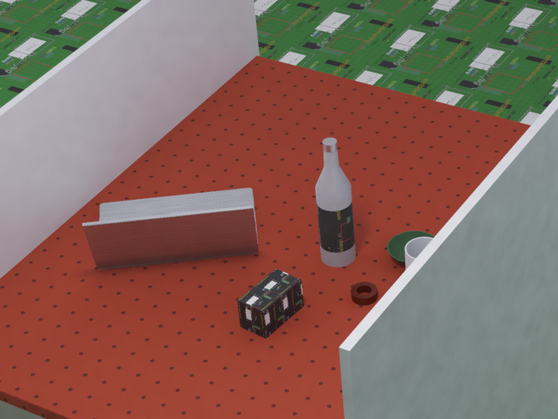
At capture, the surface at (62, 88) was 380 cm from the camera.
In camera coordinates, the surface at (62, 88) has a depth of 380 cm.
